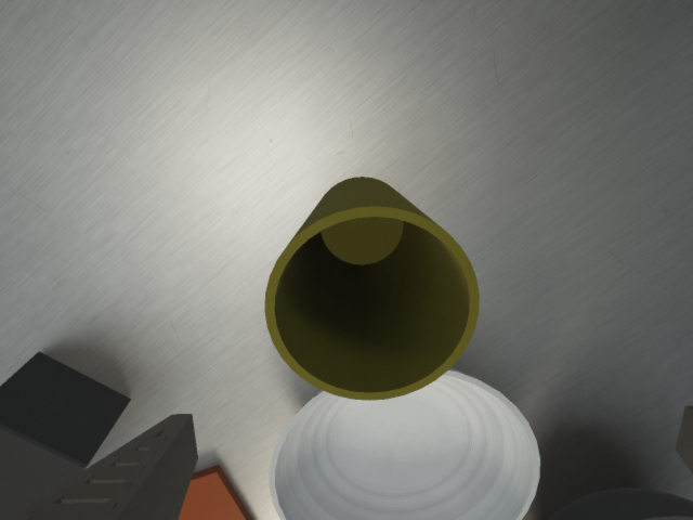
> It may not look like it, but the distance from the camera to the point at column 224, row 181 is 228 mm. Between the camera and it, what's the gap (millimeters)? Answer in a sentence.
The stated value is 228 mm.
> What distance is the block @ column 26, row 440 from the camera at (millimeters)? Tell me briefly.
217 mm.
